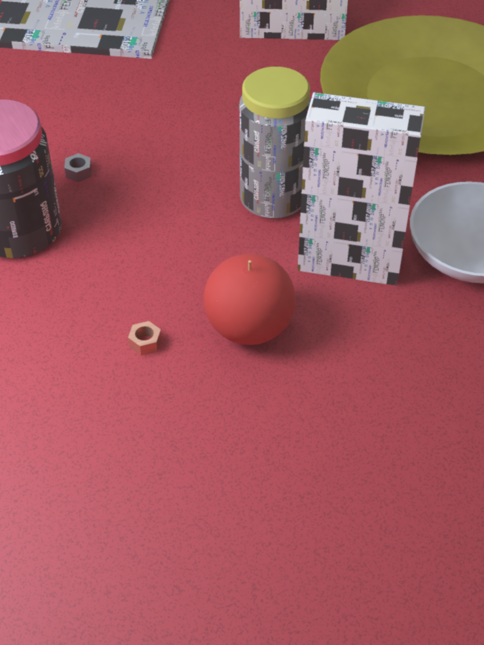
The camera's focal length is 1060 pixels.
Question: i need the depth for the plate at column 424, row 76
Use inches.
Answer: The depth is 47 inches.

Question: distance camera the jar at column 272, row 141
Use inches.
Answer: Roughly 38.1 inches.

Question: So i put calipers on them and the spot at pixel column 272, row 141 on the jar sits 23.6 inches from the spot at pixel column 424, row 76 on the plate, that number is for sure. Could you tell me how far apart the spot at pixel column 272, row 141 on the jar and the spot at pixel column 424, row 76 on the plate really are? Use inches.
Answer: 23.6 inches

